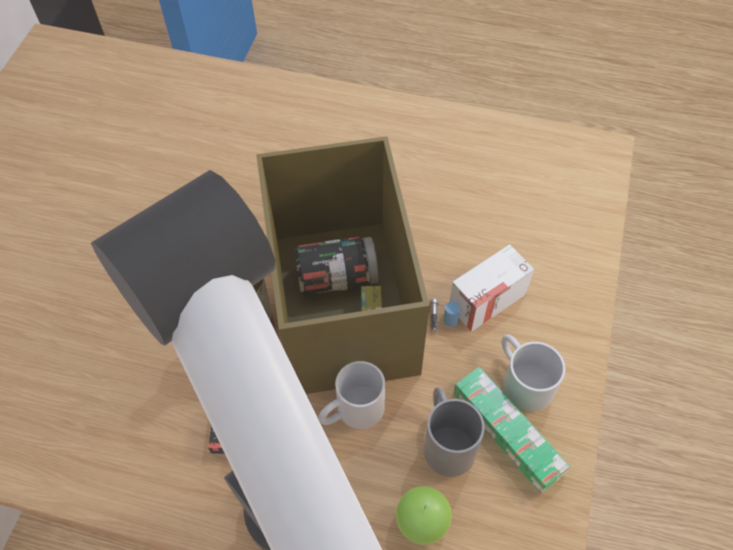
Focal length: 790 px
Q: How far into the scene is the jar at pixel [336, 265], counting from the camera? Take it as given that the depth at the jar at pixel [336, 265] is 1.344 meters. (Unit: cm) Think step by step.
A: Depth: about 134.4 cm (given)
There's nothing to calculate: the depth is 134.4 cm.
